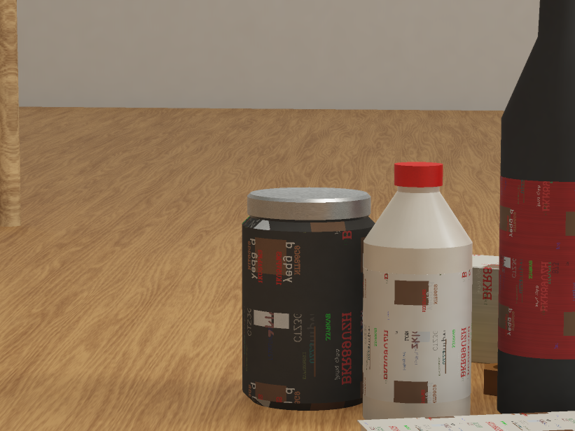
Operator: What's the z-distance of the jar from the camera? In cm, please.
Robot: 122 centimeters
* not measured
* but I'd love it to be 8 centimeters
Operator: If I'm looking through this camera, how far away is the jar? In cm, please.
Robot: 122 centimeters
